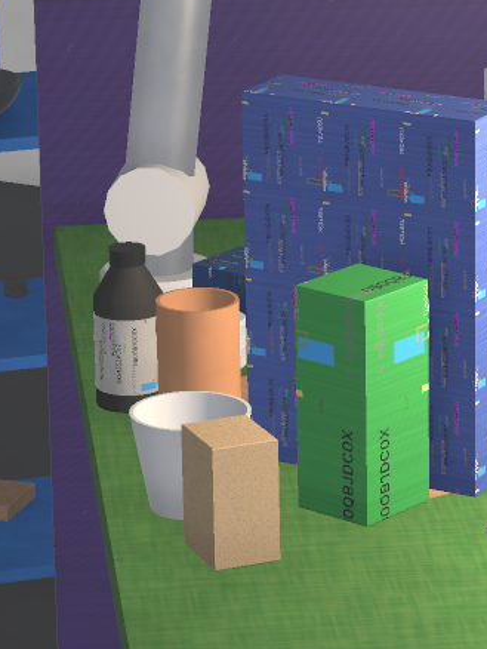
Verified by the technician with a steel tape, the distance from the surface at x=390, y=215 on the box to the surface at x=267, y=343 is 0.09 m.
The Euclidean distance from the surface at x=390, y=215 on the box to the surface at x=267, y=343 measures 0.09 m.
